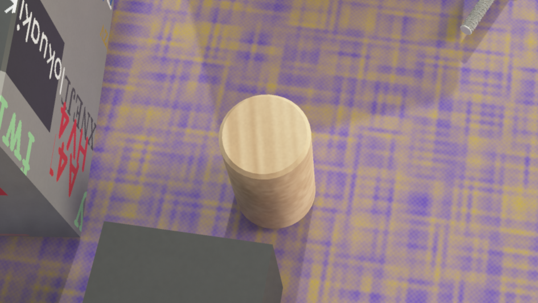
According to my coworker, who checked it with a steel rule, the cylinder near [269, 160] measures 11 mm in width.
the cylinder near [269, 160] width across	11 mm
